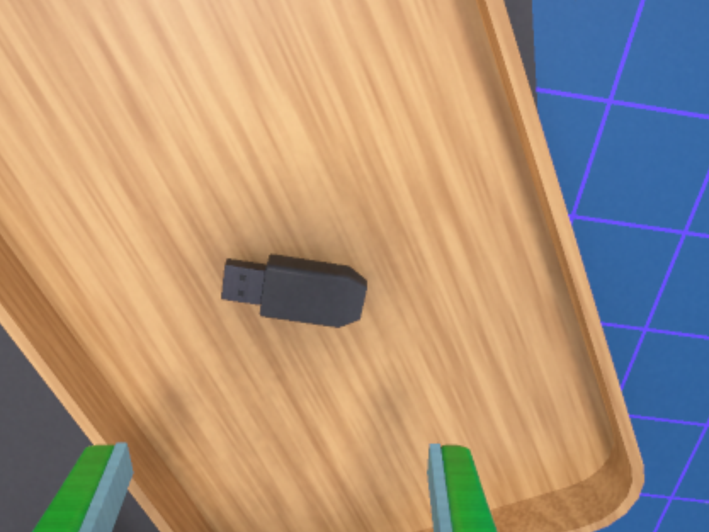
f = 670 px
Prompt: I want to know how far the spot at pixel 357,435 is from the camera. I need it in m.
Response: It's about 0.235 metres away.

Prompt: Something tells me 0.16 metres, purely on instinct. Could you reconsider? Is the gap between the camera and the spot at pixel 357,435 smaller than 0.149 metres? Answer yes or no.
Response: No

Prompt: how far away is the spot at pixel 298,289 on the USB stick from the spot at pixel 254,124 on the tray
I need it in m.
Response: Around 0.049 metres, point to point.

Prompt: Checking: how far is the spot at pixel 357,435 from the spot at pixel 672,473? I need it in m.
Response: Looks like 0.117 metres.

